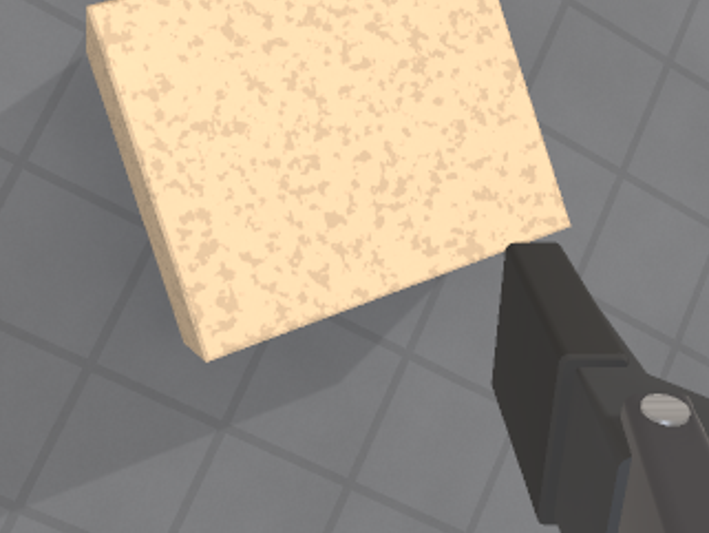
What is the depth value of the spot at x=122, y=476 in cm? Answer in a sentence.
The scene depth at the spot at x=122, y=476 is 20.7 cm.
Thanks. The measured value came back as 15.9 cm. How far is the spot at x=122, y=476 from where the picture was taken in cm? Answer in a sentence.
The distance between the lens and the spot at x=122, y=476 is 15.9 cm.
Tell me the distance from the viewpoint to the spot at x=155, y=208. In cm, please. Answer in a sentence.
Relative to the camera, the spot at x=155, y=208 sits at a depth of 12.9 cm.
